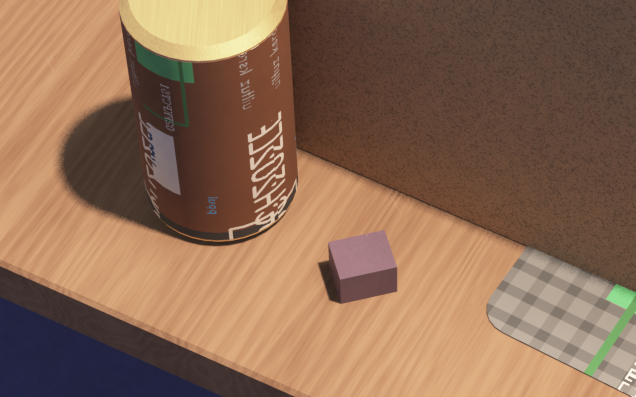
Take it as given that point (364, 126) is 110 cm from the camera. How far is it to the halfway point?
55 cm
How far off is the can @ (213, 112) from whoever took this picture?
102.3 cm
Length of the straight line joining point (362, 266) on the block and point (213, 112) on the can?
11.6 cm
